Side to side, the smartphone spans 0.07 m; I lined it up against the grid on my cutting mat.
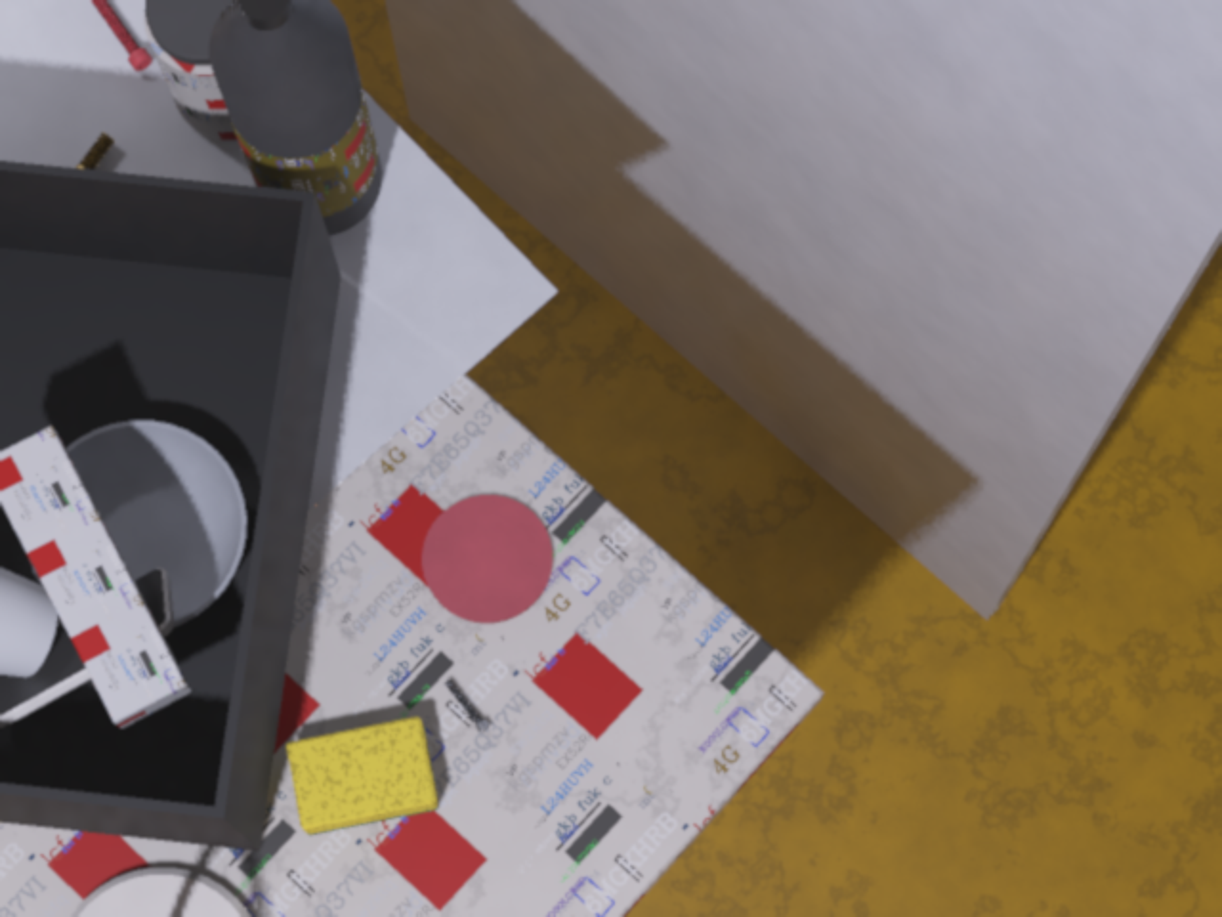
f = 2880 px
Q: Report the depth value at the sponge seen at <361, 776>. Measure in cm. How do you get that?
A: Real size ~ 6.1 cm
Edges: (353, 731), (371, 823)
Size in the image = sqrt((371 - 353)**2 + (823 - 731)**2) = 94 px
Depth = focal length * real size / size in the image = 2880 * 6.1 / 94 = 186.9 cm
